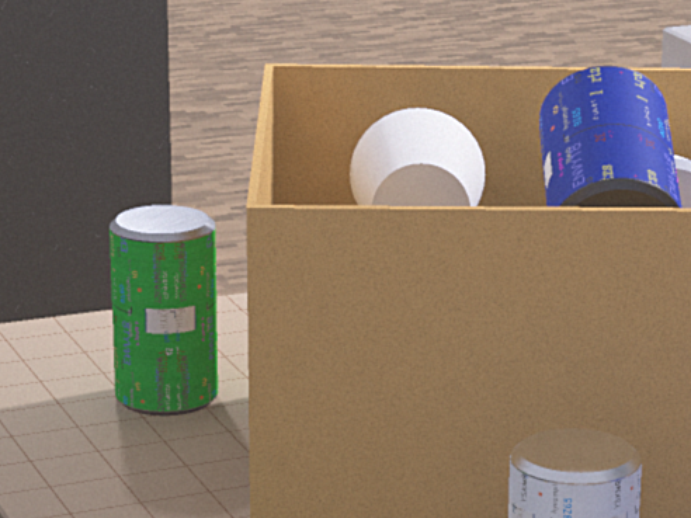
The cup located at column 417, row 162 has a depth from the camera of 1.51 metres.
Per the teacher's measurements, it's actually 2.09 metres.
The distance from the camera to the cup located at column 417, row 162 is 2.09 metres.
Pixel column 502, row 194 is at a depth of 2.31 metres.
